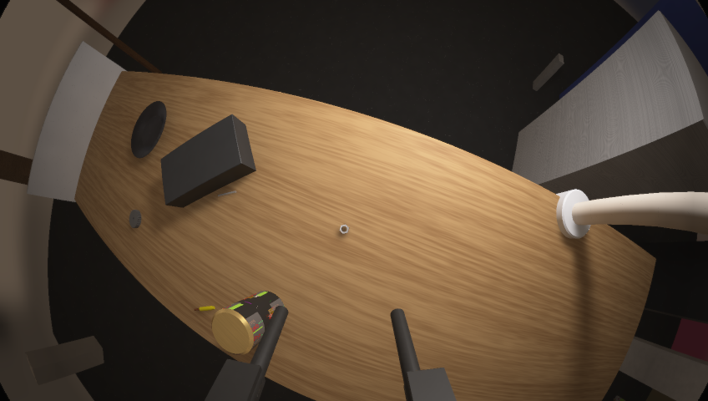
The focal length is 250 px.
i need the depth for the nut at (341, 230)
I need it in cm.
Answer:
37.1
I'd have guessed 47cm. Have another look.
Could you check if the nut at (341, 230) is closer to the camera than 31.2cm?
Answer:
No.
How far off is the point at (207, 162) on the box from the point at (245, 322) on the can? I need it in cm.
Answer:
26.3
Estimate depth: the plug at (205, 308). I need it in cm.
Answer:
37.7
